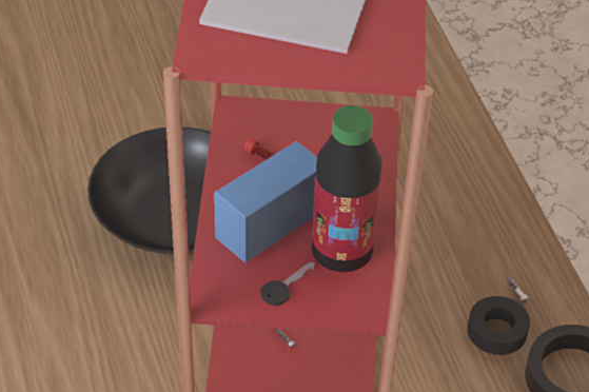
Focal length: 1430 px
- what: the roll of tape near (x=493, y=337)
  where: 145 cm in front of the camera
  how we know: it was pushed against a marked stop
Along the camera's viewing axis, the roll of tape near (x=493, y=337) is 145 cm out.
